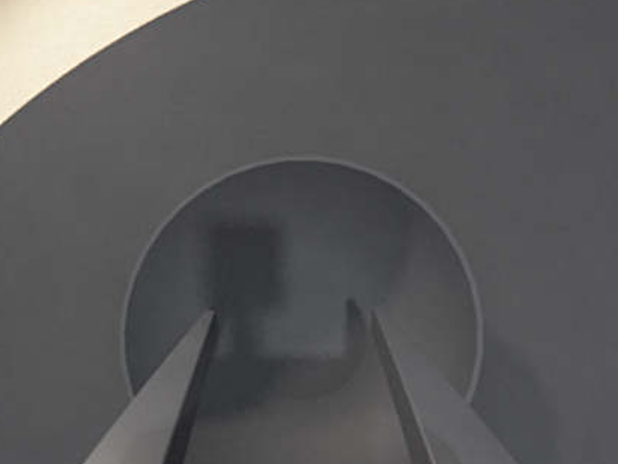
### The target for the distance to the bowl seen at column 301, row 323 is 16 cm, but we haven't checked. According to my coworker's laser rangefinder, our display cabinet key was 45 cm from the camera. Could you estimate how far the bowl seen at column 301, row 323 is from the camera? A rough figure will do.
Approximately 22 cm.

